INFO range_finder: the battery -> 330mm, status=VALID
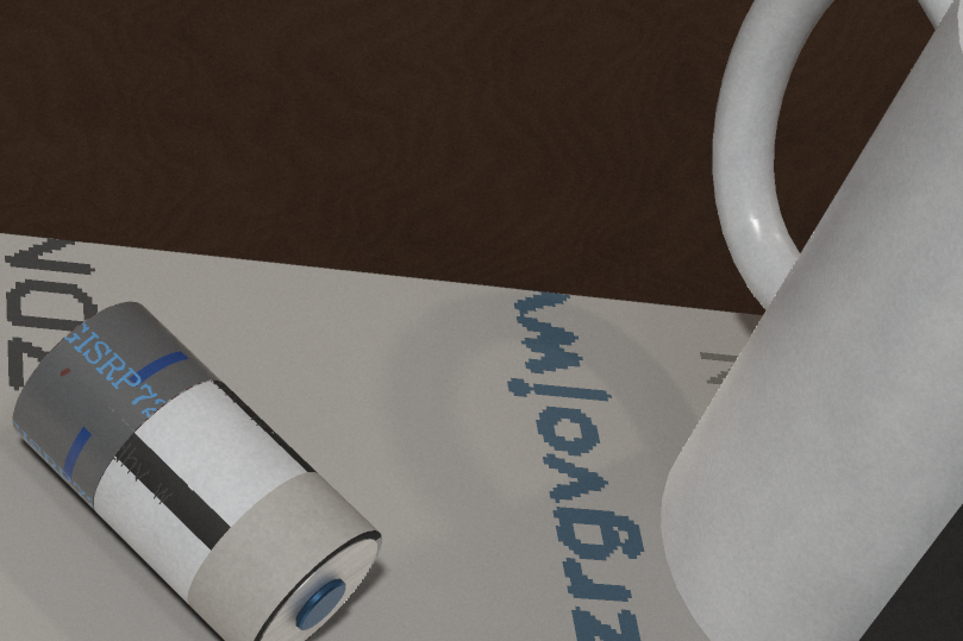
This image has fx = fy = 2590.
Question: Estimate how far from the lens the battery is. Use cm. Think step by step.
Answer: Depth = 33.0 cm (as stated)
Answer: 33.0 cm
